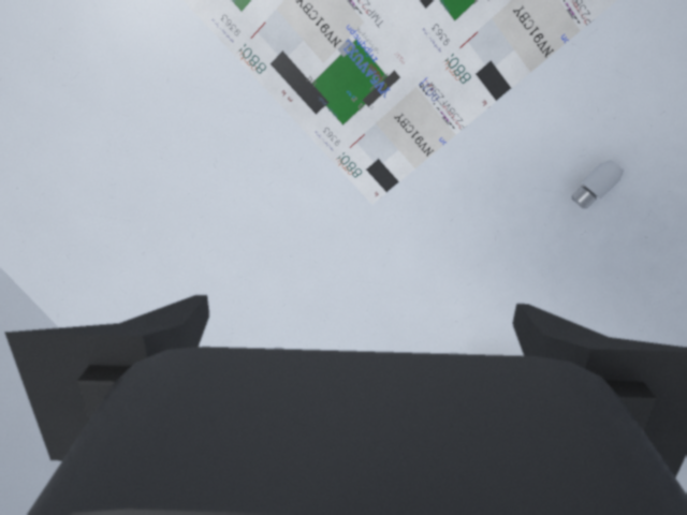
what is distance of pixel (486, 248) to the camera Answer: Roughly 415 mm
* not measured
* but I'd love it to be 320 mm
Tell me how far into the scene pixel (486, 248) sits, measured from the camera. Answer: Roughly 415 mm
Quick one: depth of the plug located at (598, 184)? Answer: Roughly 367 mm
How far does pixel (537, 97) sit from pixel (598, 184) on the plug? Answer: Roughly 81 mm
